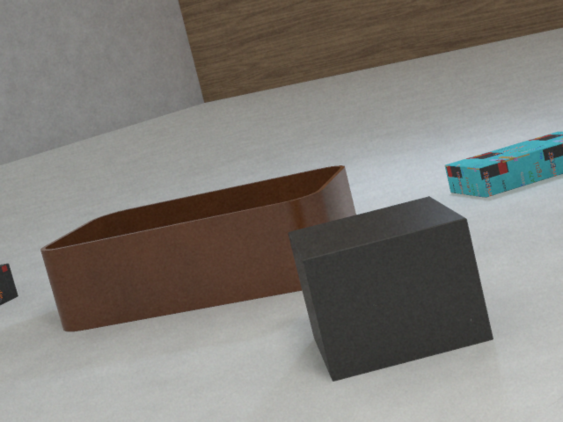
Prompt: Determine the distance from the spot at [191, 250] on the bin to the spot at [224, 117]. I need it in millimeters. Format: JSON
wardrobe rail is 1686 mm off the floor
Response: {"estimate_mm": 2937}

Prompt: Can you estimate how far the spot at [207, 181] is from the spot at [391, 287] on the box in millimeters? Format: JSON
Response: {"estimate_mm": 1416}

